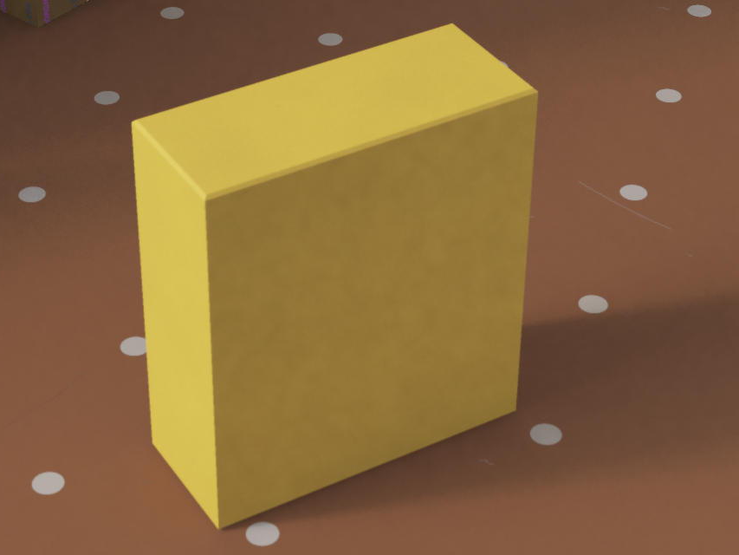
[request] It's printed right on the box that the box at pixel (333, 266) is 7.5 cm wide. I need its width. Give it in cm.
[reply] 7.5 cm
